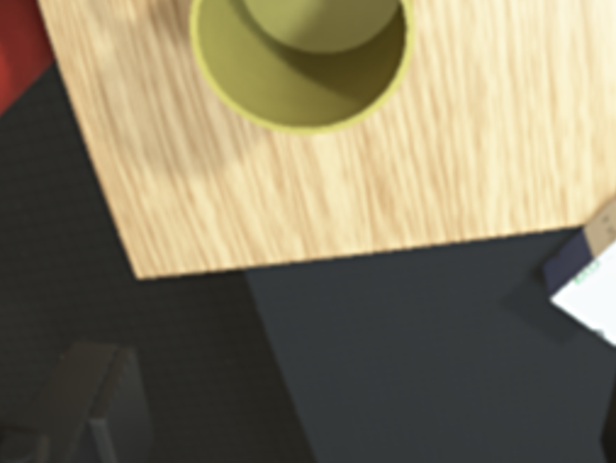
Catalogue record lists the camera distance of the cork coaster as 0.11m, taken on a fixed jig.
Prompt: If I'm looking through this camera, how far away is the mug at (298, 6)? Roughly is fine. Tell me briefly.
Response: 0.37m or so.

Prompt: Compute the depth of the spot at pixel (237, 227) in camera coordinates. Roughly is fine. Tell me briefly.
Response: Roughly 0.46m.

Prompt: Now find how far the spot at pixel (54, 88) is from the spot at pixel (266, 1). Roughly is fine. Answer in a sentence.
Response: That's roughly 0.98m.

